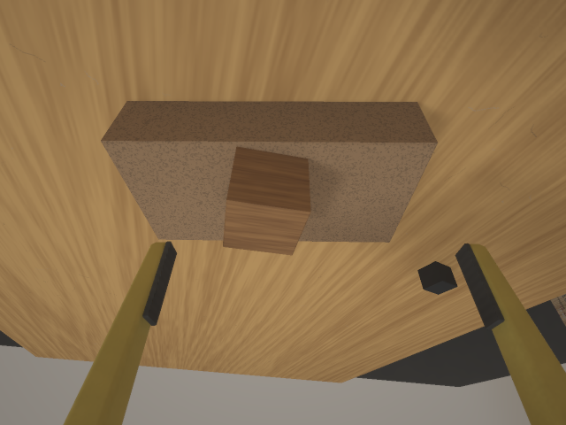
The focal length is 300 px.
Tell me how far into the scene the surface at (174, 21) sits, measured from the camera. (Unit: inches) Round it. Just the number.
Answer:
4
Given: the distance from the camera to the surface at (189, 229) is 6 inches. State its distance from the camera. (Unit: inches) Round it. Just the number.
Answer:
6
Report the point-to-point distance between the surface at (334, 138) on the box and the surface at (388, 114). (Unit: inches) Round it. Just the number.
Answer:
1
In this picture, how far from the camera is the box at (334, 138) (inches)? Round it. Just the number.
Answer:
4
